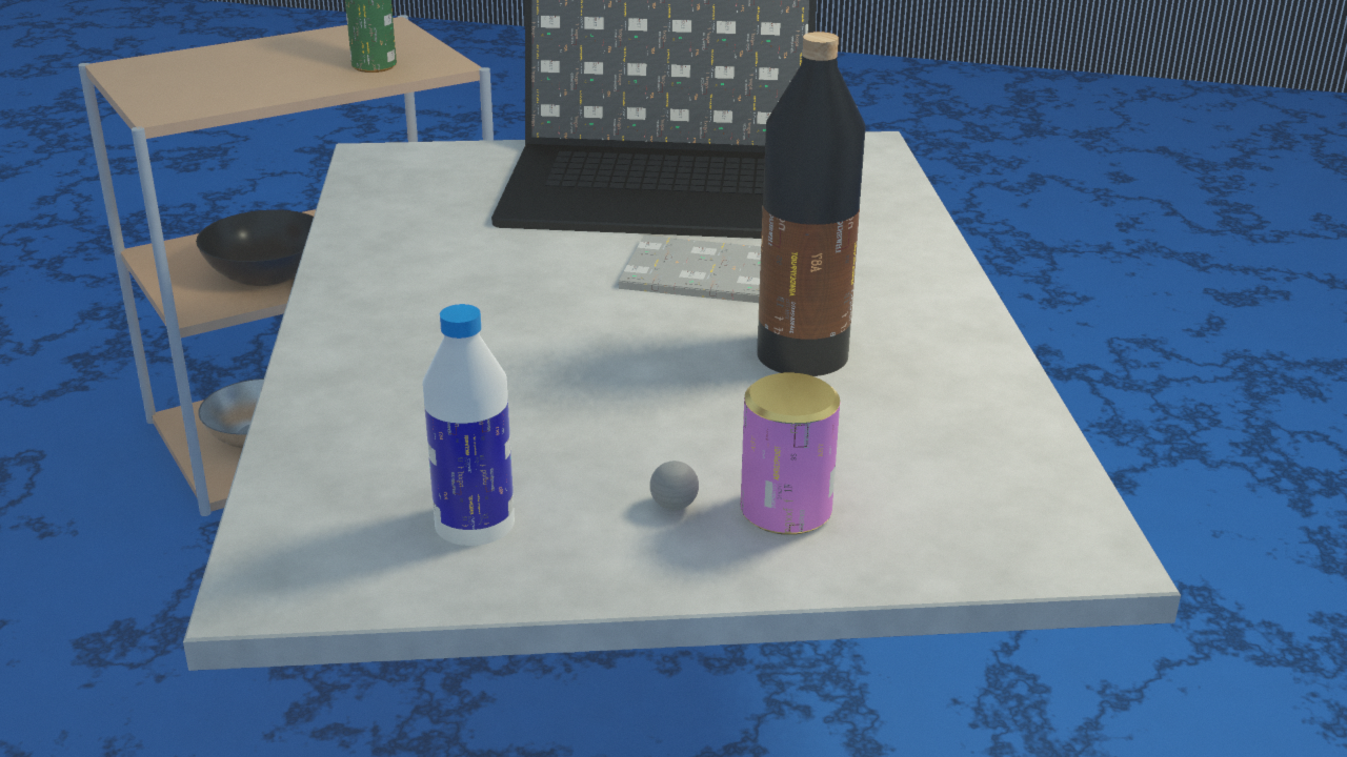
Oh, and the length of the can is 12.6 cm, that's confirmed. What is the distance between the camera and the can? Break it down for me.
True span = 12.6 cm (given)
Edge pixels: (786, 534), (793, 374)
Apparent span = √((793 - 786)² + (534 - 374)²) = 160 px
Focal length ≈ 1510 px
Depth = focal length × true span / apparent span = 1510 × 12.6 / 160 = 118.9 cm
